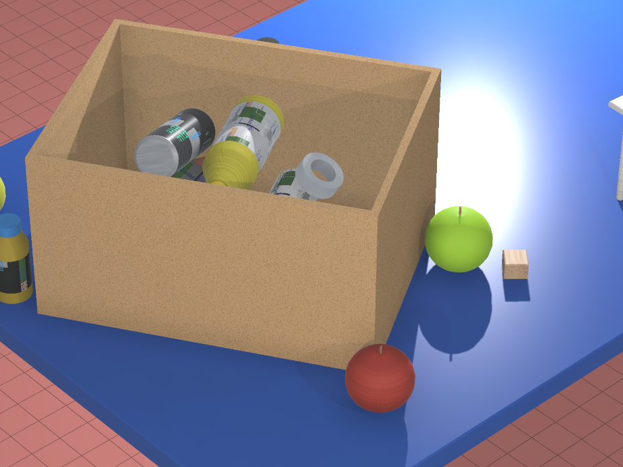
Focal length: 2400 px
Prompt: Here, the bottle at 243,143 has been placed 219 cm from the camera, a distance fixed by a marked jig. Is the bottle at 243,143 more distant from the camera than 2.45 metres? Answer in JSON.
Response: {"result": false}

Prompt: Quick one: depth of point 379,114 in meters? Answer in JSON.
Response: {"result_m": 2.27}

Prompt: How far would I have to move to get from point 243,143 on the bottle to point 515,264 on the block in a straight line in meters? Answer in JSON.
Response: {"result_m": 0.28}

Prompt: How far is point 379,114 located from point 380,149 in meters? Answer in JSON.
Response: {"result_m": 0.04}

